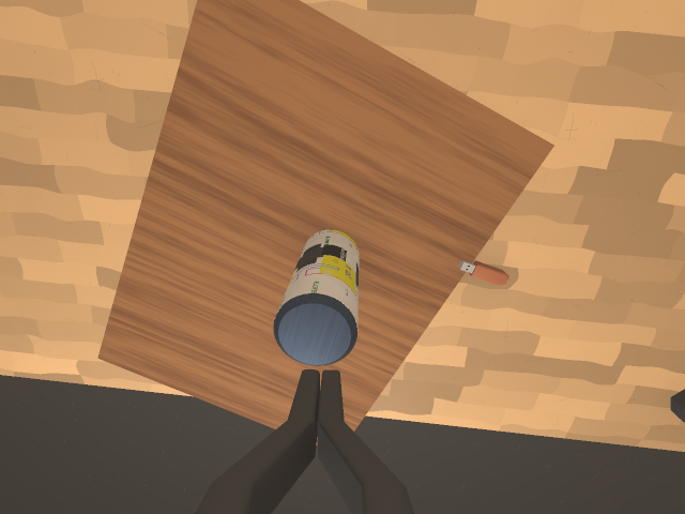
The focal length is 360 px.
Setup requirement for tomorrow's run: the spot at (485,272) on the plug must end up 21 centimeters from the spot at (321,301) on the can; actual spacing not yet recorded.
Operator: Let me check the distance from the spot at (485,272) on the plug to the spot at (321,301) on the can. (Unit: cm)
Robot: 18.8
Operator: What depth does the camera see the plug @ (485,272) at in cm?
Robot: 33.6
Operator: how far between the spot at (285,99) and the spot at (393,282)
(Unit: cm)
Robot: 19.1
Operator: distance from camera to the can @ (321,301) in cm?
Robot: 21.7
